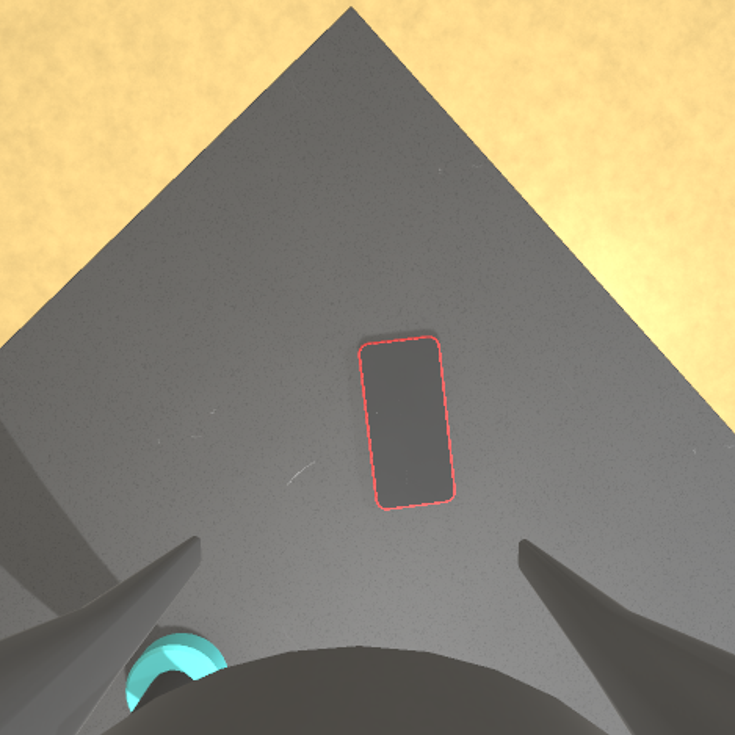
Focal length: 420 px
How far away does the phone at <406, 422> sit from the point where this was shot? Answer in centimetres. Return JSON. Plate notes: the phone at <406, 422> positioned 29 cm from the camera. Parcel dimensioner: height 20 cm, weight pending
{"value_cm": 29}
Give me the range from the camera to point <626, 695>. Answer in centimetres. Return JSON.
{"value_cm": 5.9}
